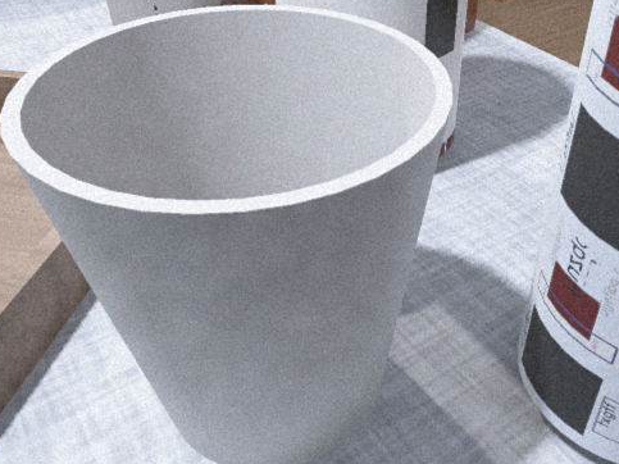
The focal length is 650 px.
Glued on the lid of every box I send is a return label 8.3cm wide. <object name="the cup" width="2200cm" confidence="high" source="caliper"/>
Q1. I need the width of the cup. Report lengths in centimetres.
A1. It looks closer to 7.5cm, so I'd double-check that 2200cm.

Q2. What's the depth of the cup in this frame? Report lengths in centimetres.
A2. 10.2cm

